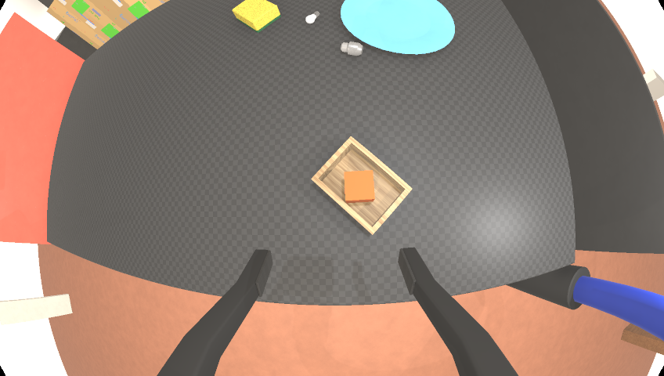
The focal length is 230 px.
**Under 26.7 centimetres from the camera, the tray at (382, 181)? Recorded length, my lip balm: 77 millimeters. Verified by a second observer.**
no

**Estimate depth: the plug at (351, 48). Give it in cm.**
around 35.6 centimetres

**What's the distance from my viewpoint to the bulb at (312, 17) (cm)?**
around 38.5 centimetres

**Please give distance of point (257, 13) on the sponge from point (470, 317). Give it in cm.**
around 56.3 centimetres

